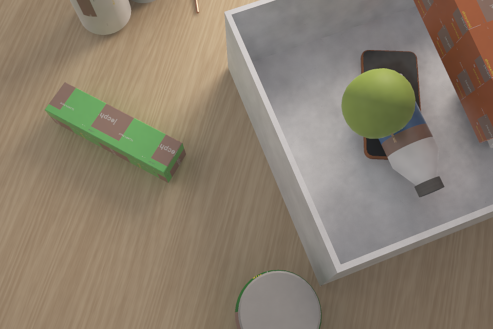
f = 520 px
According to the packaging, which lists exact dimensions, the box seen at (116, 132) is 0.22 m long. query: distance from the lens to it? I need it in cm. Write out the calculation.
True size ≈ 22.0 cm (your figure)
Endpoints: (53, 98), (178, 164)
Size in pixels = √((178 − 53)² + (164 − 98)²) = 141 px
Depth = focal length × true size / size in pixels = 520 × 22.0 / 141 = 81.1 cm
